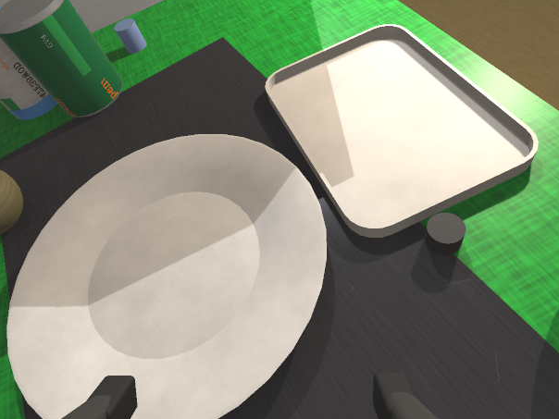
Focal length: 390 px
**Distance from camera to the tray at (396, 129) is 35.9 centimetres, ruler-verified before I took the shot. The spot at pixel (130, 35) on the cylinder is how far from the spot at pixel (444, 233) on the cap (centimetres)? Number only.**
48

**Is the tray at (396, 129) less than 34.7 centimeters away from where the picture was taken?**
no

